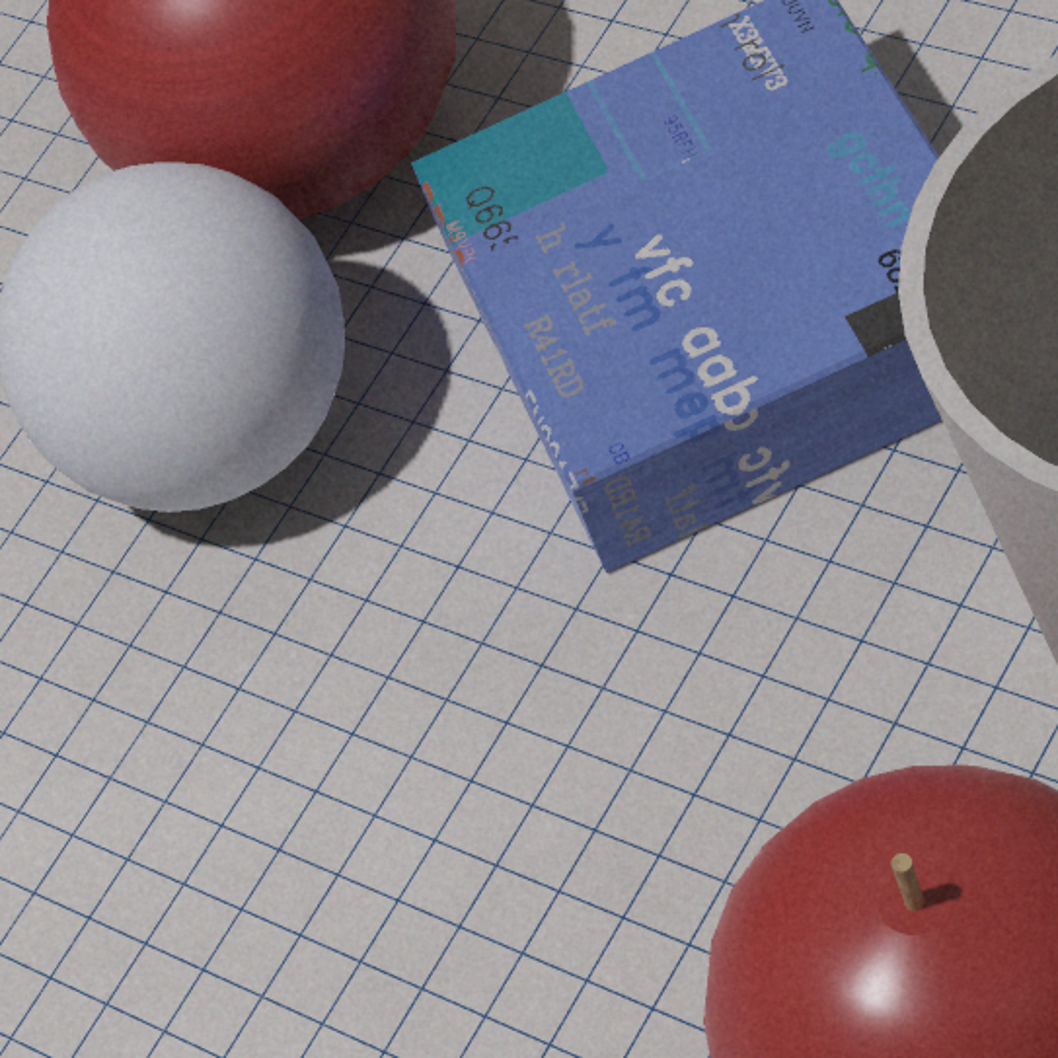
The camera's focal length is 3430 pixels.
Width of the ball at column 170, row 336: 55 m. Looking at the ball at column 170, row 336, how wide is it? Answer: I think there's been a mix-up: it looks like 55 millimeters, not 55 m.
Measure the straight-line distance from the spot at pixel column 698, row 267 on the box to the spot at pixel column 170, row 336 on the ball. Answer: 84 millimeters.
